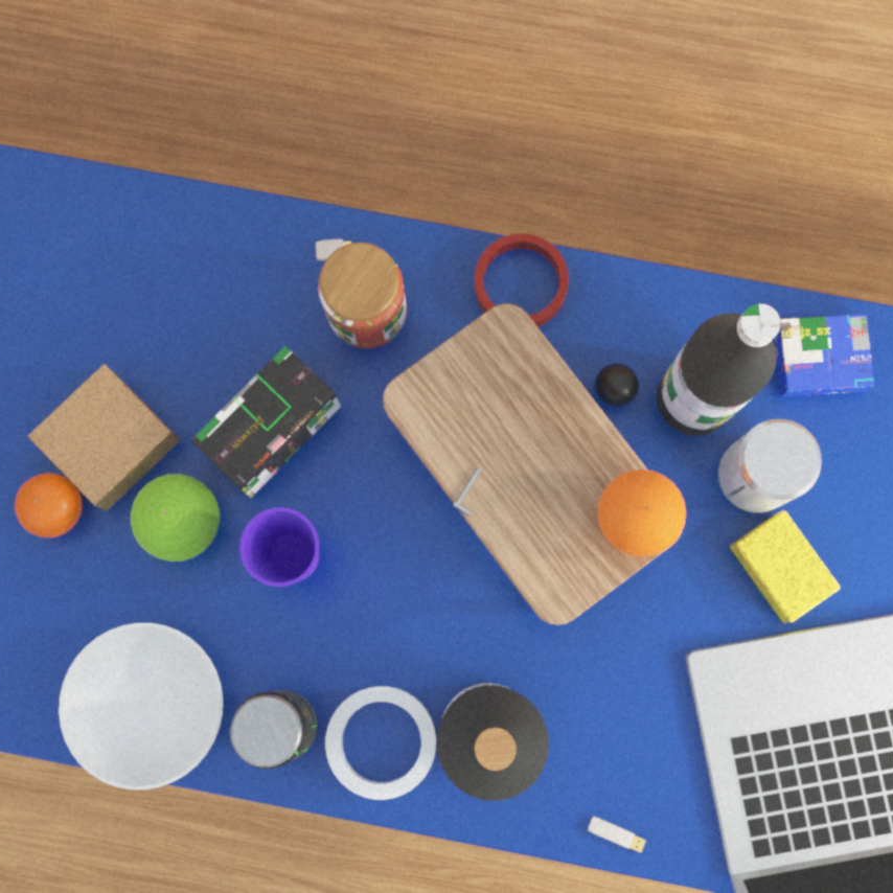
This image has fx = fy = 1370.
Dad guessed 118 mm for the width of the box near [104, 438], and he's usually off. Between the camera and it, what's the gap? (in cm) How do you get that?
Real size ≈ 9.9 cm
Edge pixels: (65, 475), (141, 402)
Size in the image = √((141 - 65)² + (475 - 402)²) = 105 px
Distance from the camera = focal length × real size / size in the image = 1370 × 9.9 / 105 = 129.2 cm
